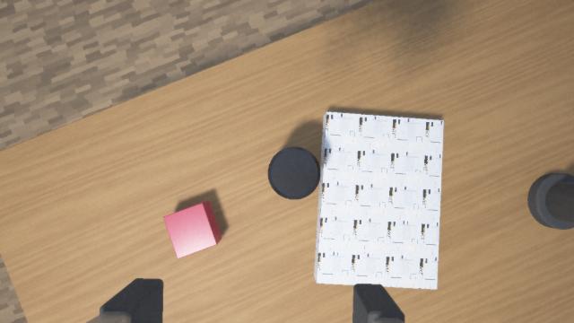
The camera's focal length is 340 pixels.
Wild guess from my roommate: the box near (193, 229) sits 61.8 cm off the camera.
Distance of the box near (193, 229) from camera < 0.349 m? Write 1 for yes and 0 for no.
0
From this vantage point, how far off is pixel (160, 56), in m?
Somewhere near 1.226 m.
